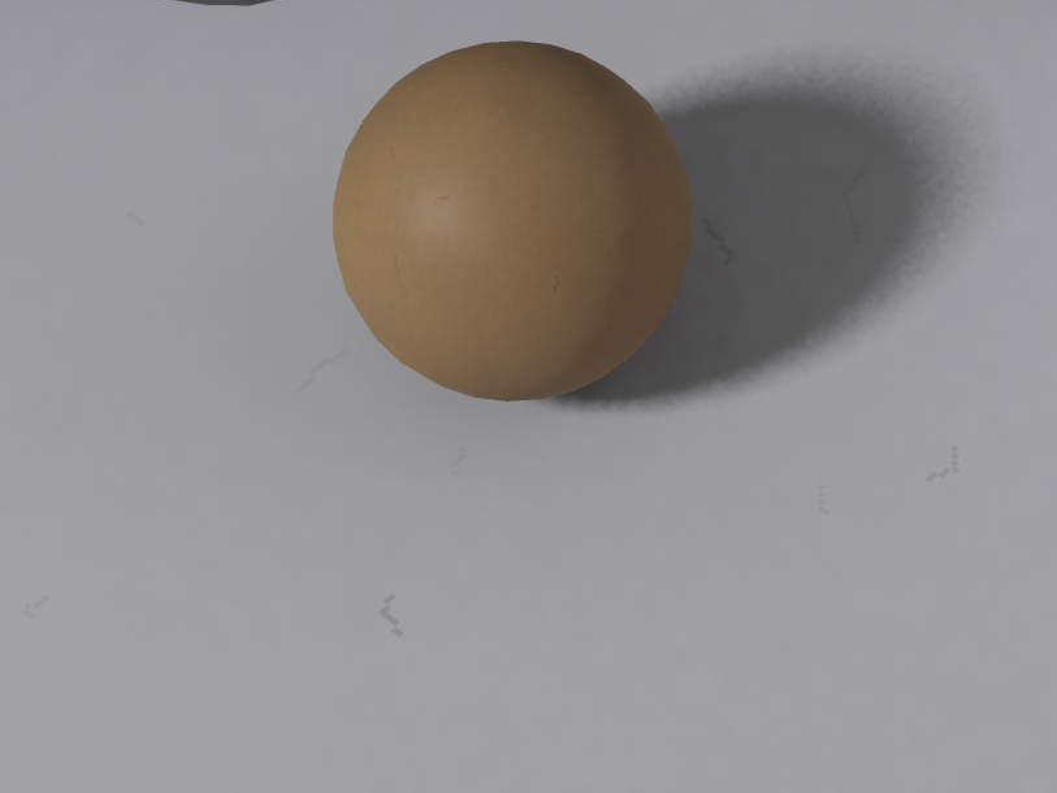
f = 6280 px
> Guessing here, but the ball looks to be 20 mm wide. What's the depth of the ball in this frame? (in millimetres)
726
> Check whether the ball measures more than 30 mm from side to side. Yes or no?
yes
